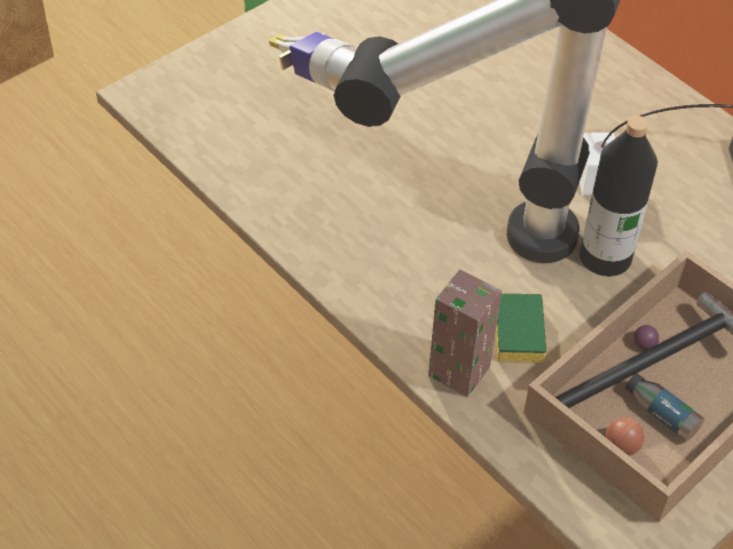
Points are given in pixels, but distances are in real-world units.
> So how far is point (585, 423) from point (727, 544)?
1.18 m
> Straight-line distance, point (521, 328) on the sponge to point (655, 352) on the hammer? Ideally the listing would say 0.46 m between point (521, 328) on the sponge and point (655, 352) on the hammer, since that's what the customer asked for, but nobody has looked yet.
0.21 m
